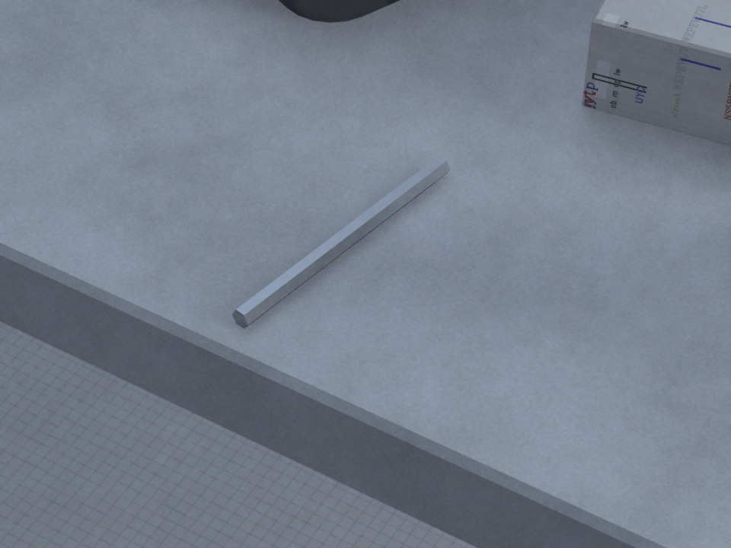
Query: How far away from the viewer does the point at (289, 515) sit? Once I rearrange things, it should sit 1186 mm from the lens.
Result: approx. 1539 mm
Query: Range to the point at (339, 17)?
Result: approx. 574 mm
